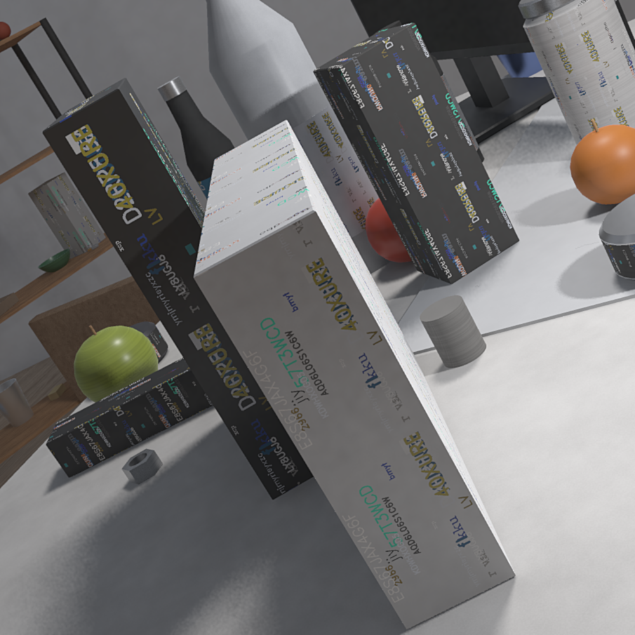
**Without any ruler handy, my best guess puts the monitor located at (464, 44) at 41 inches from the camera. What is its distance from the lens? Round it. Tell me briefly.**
About 47 inches.

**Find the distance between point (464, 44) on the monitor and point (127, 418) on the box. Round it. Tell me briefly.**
Straight line: 25 inches.

